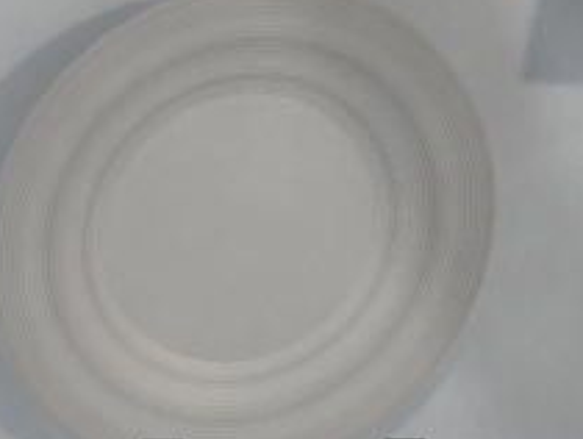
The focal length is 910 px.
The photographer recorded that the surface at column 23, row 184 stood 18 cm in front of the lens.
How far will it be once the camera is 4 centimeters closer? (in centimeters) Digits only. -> 14
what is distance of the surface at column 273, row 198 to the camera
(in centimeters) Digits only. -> 21.2
